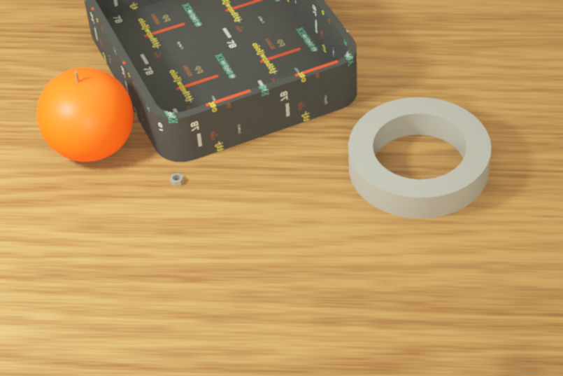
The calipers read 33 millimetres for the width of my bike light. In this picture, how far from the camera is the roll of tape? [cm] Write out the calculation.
True size ~ 11.3 cm
Edge pixels: (349, 157), (489, 157)
Size in pixels = 489 - 349 = 140 px
Focal length ~ 1350 px
Distance from the camera = focal length * true size / size in pixels = 1350 * 11.3 / 140 = 109.0 cm
